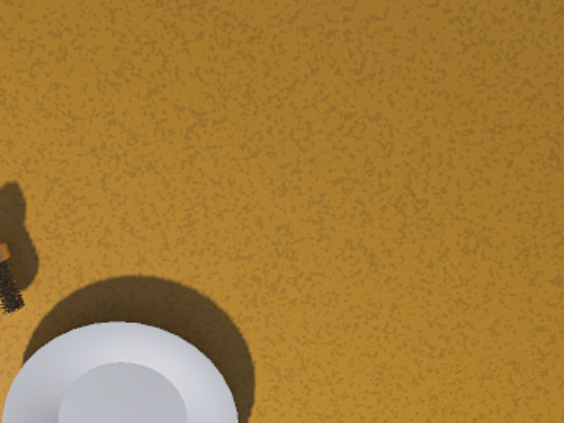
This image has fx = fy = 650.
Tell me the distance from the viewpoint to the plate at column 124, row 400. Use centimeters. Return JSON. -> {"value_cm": 44.3}
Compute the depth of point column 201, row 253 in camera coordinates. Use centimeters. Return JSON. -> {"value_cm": 42.7}
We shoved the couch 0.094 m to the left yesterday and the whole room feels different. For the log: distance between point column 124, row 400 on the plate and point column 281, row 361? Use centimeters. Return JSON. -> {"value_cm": 11.1}
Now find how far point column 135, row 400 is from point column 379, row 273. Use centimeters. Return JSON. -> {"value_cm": 18.7}
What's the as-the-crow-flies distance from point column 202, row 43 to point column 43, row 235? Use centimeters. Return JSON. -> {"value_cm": 16.2}
